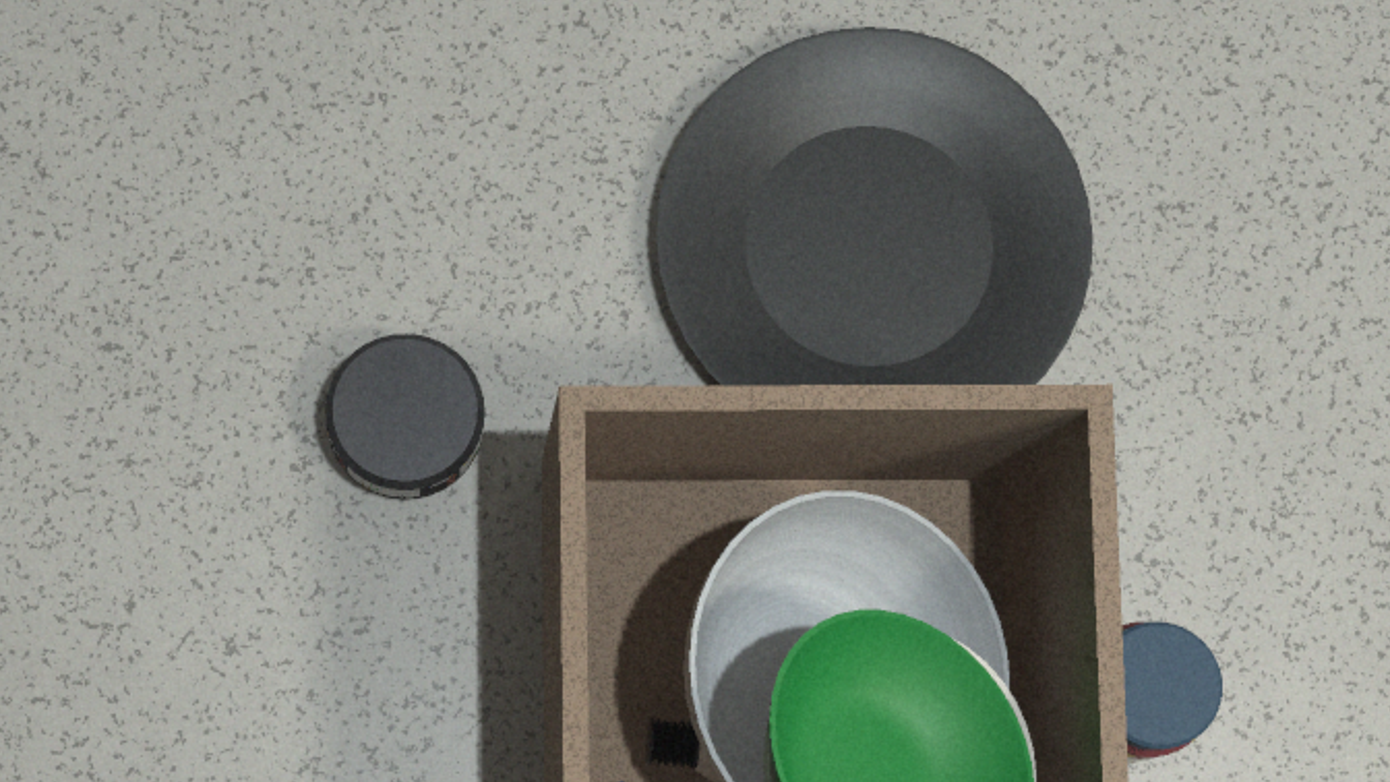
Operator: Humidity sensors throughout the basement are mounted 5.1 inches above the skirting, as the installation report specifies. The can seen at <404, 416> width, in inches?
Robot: 3.3 inches
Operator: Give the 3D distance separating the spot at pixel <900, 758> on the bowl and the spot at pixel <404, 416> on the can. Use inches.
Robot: 12.5 inches
